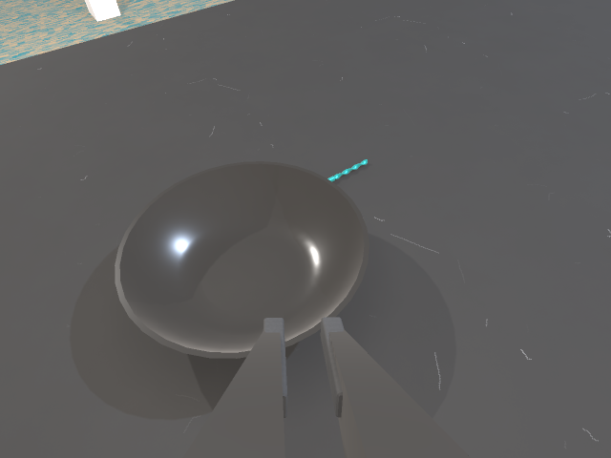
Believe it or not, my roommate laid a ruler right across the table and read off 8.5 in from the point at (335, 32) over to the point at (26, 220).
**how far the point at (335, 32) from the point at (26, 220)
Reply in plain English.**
In the real scene, the point at (335, 32) and the point at (26, 220) are separated by 8.5 in, point to point.

